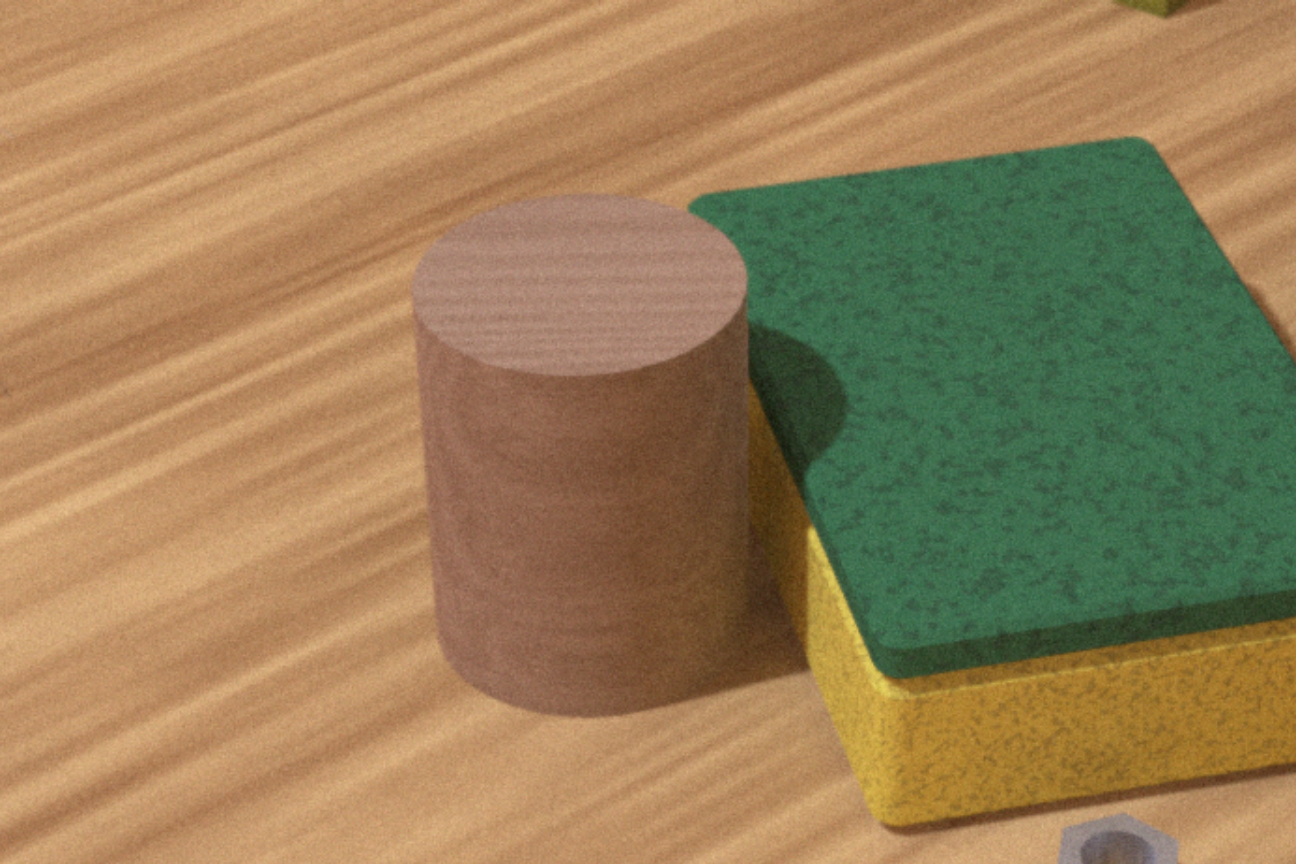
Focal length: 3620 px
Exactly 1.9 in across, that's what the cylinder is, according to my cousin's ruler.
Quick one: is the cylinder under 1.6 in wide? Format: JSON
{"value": false}
